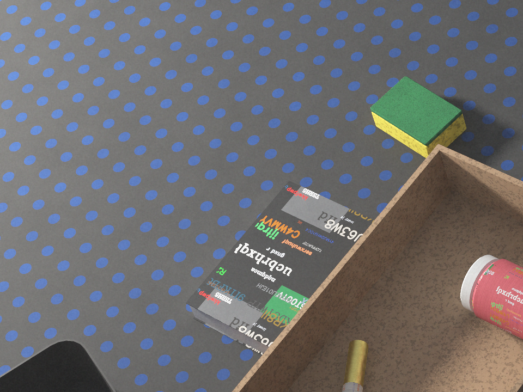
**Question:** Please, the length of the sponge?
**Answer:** Around 0.3 ft long.

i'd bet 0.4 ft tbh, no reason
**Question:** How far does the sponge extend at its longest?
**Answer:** I'd put the sponge at 0.3 ft.

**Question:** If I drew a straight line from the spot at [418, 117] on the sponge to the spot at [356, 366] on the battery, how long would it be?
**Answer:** Estimated: 1.1 ft.

